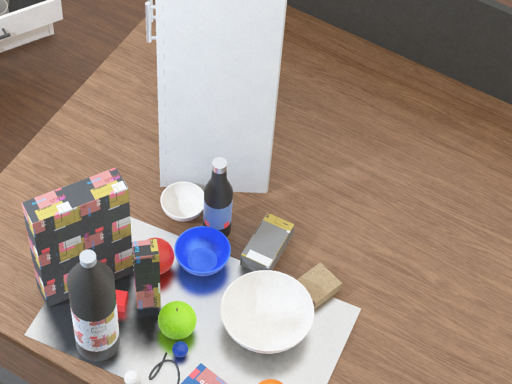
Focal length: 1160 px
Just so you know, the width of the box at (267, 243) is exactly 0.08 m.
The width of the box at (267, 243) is 0.08 m.
